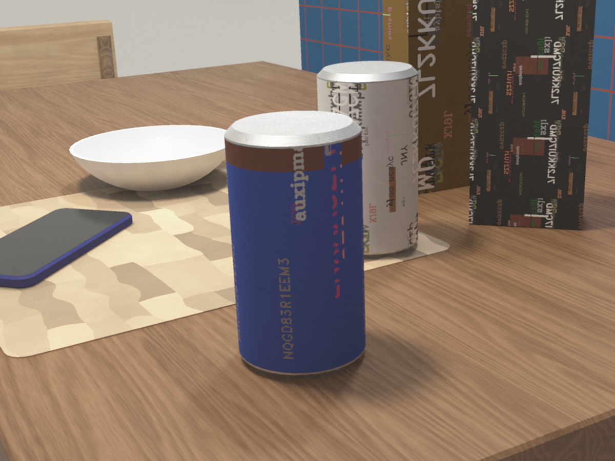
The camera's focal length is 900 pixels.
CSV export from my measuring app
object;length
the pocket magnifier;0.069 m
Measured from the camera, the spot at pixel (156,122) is 1.068 m away.
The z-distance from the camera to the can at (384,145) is 0.571 m.
